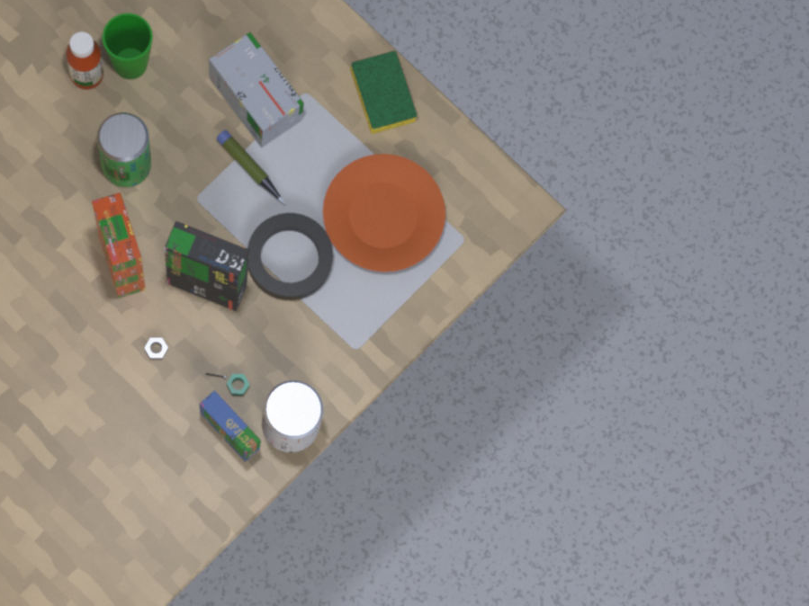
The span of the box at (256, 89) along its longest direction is 0.13 metres.
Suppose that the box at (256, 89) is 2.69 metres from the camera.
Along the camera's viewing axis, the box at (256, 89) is 2.69 metres out.
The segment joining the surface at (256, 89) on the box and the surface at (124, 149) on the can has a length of 0.2 metres.
